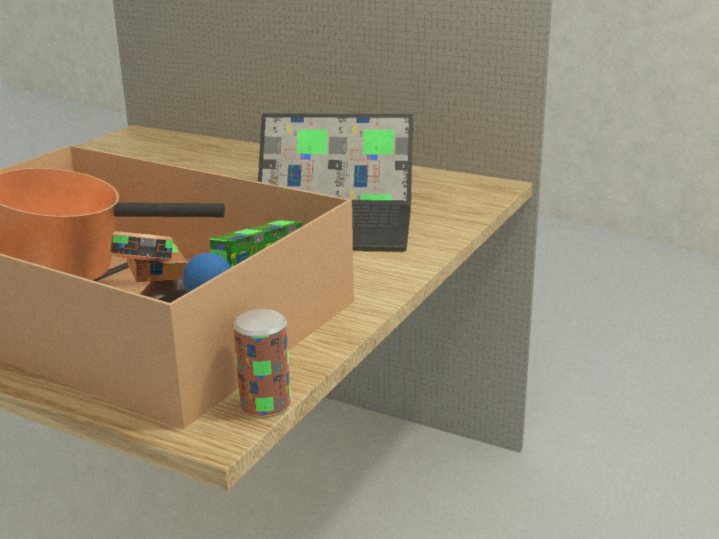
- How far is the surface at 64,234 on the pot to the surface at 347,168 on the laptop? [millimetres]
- I'd say 640 mm.
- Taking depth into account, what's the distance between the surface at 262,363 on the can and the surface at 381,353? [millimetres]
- Roughly 1200 mm.
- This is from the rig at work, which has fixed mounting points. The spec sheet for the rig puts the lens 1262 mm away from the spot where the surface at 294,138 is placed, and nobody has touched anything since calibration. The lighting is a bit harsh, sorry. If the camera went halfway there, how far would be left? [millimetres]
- Going by the figure you gave, it's 631 mm.
